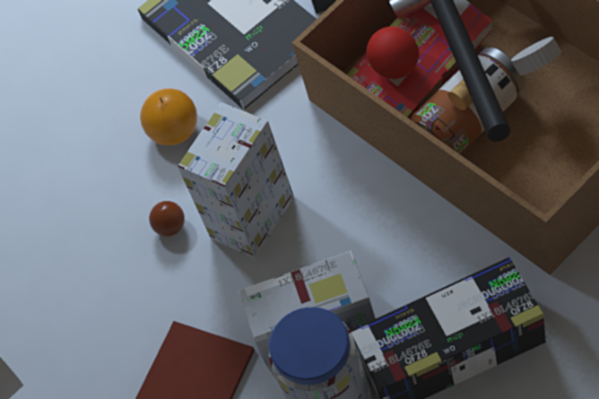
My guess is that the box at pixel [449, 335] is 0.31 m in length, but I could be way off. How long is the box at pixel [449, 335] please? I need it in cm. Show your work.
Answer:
Depth: about 159.3 cm
Endpoints: (367, 373), (533, 297)
Size in the image = sqrt((533 - 367)^2 + (373 - 297)^2) = 183 px
Focal length: about 1520 px
Physical size = depth * size in the image / focal length = 159.3 * 183 / 1520 = 19.2 cm
